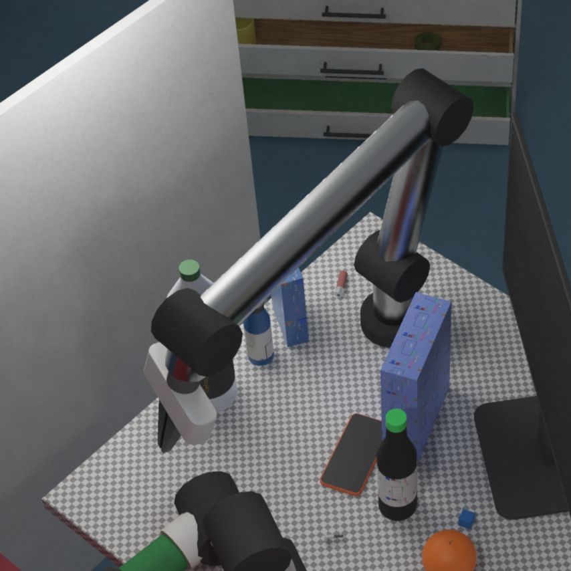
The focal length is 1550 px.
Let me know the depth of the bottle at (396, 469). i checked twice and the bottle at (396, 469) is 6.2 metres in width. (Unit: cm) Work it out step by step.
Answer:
6.2 metres can't be right, so I'll go by the picture.
Physical size: about 5.9 cm
Edges: (376, 464), (416, 464)
Apparent size = 416 - 376 = 40 px
Distance = focal length * physical size / apparent size = 1550 * 5.9 / 40 = 228.6 cm
